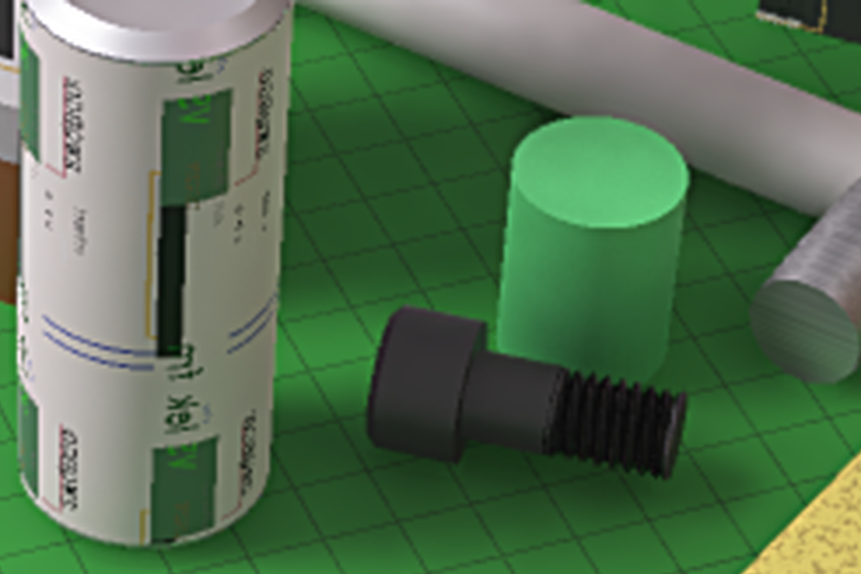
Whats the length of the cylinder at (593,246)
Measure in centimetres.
~5.3 centimetres

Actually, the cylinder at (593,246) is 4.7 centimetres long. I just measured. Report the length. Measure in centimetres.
4.7 centimetres

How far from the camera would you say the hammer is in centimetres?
~96.2 centimetres

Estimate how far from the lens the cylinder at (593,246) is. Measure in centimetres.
~90.7 centimetres

